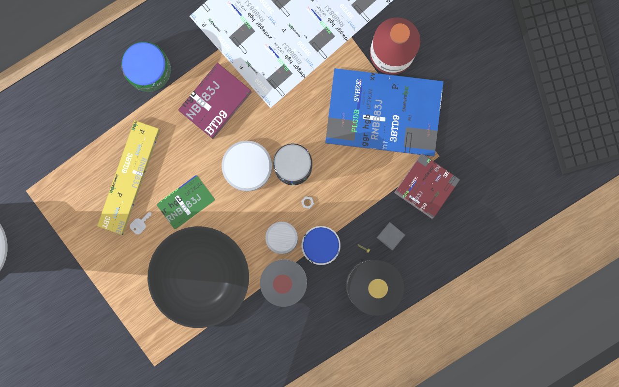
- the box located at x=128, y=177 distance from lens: 11.1 ft
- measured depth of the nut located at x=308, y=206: 11.2 ft
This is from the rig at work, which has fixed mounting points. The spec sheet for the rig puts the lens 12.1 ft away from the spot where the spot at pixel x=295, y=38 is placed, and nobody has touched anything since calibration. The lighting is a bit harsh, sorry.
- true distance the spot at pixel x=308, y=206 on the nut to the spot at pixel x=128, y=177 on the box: 1.1 ft
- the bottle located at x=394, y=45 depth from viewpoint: 11.2 ft
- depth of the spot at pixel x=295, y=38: 12.1 ft
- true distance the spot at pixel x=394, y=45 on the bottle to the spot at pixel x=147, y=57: 1.5 ft
